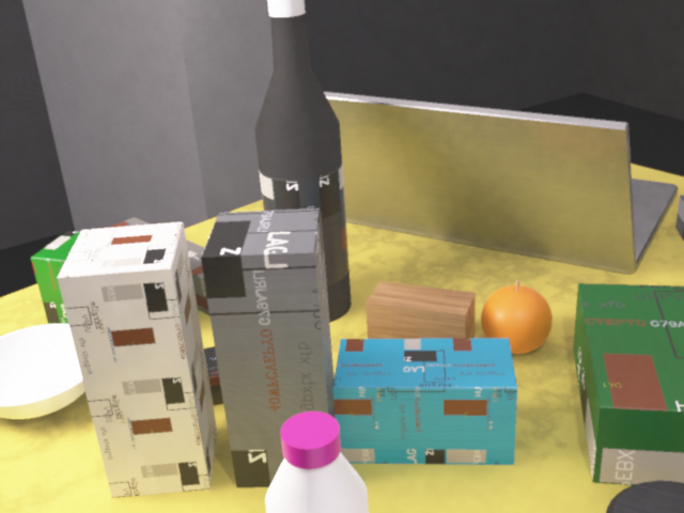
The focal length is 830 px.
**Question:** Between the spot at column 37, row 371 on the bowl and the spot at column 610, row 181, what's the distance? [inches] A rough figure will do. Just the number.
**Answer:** 21

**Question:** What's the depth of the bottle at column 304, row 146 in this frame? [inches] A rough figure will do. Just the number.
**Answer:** 28

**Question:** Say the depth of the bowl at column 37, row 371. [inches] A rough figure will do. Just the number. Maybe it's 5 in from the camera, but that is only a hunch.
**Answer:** 29

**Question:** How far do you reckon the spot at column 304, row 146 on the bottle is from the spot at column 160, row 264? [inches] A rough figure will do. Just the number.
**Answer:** 9

